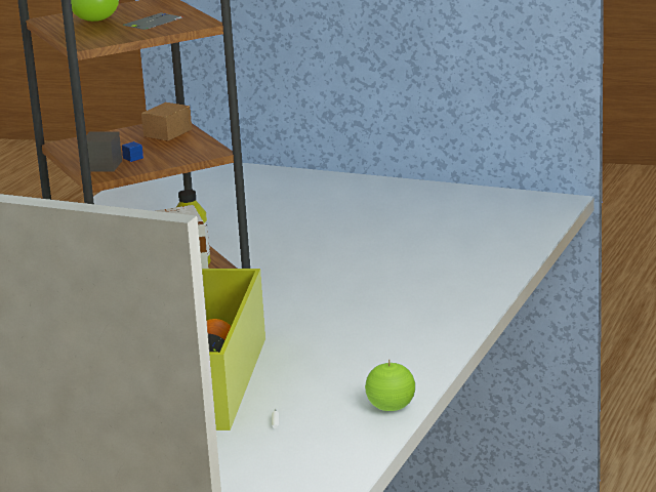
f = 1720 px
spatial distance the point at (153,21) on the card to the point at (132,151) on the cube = 21cm
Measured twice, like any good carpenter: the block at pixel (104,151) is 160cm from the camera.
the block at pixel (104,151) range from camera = 160cm
